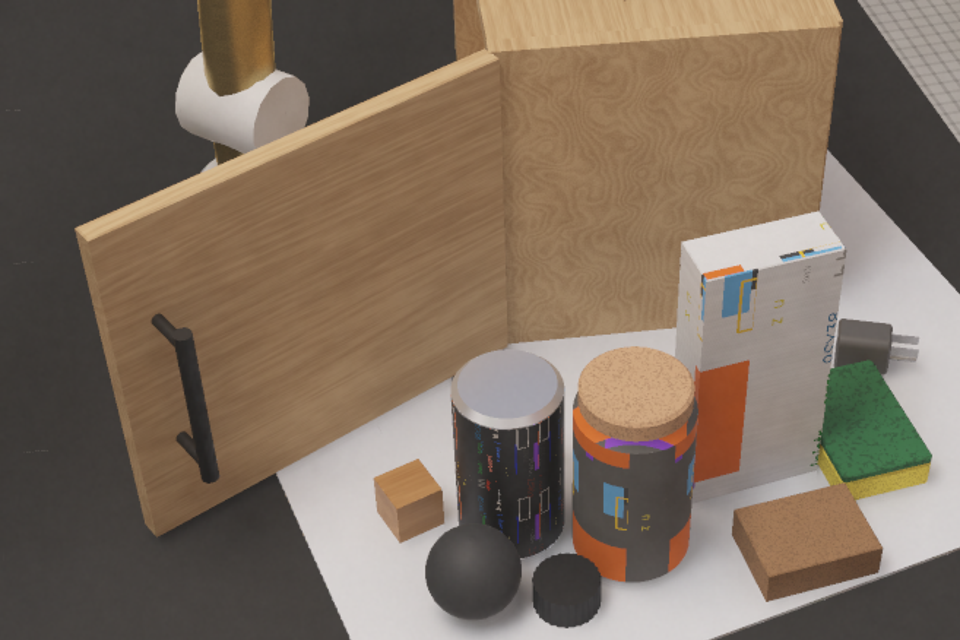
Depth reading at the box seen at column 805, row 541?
About 108.5 centimetres
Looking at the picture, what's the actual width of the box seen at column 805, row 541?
About 7.9 centimetres
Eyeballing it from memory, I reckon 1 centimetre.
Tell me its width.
About 7.9 centimetres
